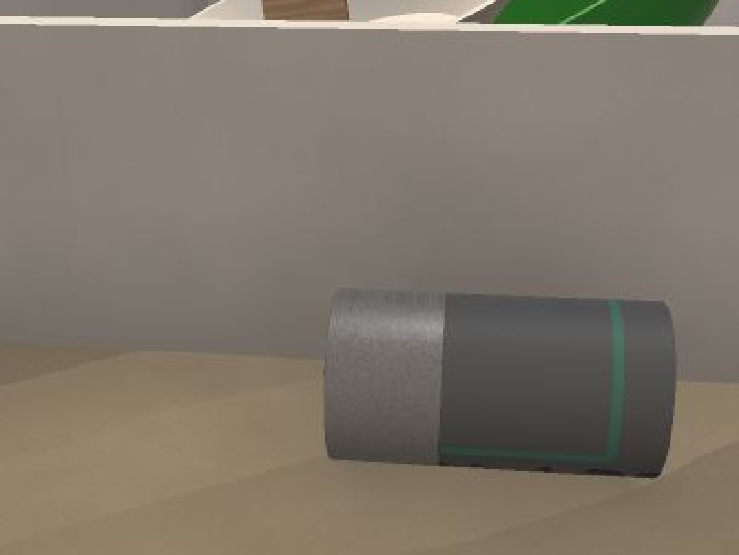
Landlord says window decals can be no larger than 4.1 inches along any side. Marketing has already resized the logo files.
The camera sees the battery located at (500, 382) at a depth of 7.2 inches.
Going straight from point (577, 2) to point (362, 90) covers 9.1 inches.
